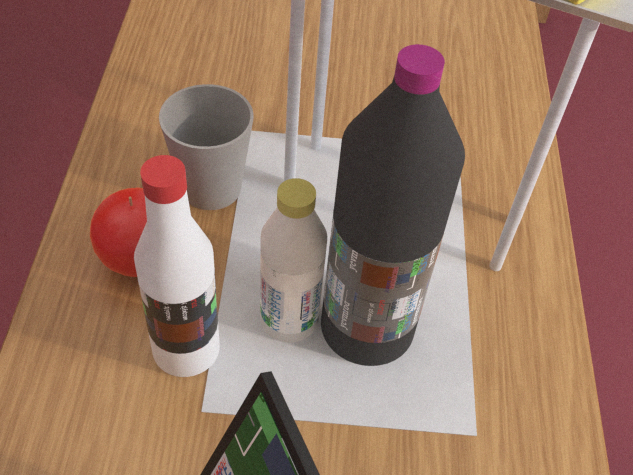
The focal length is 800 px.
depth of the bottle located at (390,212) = 55.8 centimeters
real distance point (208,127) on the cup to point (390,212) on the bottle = 32.7 centimeters
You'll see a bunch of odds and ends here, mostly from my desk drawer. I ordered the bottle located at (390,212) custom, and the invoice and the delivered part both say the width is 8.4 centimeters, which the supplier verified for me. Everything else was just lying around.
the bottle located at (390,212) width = 8.4 centimeters
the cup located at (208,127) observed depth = 82.5 centimeters
